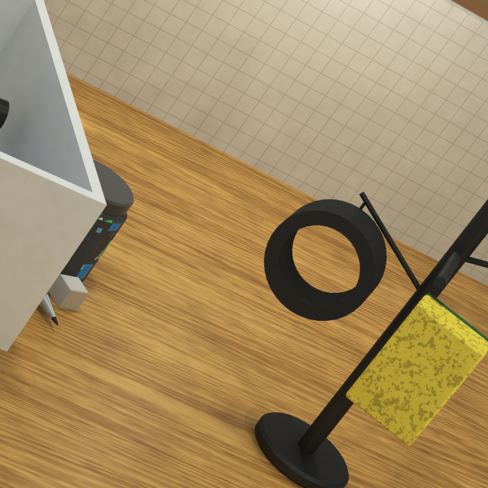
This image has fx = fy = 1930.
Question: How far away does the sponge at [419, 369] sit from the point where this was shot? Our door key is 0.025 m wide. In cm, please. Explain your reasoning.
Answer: Physical size ≈ 6.7 cm
Endpoints: (386, 343), (451, 395)
Size in the image = √((451 − 386)² + (395 − 343)²) = 83 px
Depth = focal length × physical size ÷ size in the image = 1930 × 6.7 ÷ 83 = 155.8 cm
